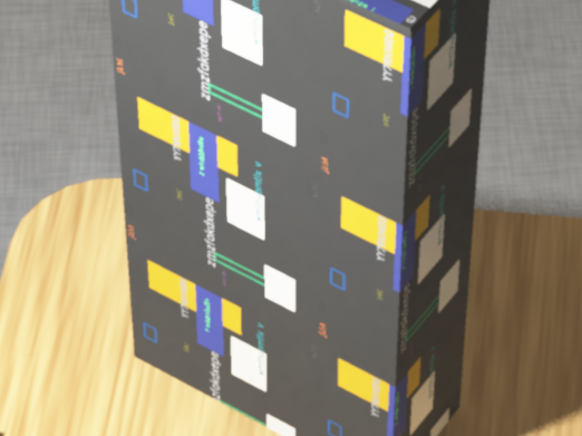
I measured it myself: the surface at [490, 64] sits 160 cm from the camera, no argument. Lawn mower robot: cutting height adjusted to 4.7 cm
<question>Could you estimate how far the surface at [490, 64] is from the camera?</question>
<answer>160 cm</answer>
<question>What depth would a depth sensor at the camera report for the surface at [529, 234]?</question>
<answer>112 cm</answer>
